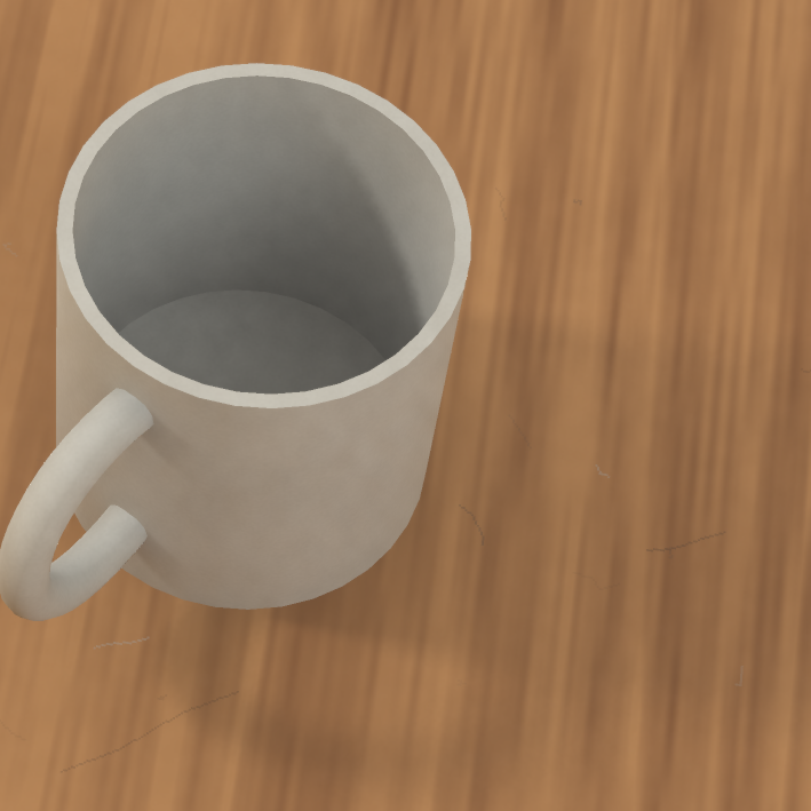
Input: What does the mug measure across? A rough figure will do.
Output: ~7 cm
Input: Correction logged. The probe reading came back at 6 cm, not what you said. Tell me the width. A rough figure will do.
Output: 6 cm
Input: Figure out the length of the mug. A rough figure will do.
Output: ~9 cm
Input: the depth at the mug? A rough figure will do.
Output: ~54 cm
